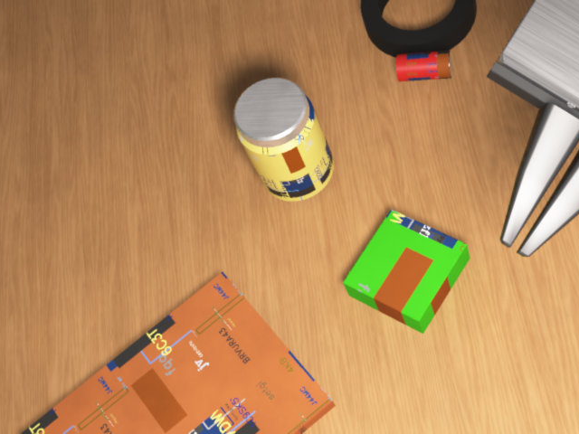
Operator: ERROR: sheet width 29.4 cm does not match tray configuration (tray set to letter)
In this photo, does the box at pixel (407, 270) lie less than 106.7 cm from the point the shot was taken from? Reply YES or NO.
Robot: YES
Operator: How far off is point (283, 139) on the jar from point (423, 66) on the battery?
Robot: 18 cm
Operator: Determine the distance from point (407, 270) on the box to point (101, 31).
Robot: 46.5 cm
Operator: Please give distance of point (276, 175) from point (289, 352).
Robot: 15.7 cm
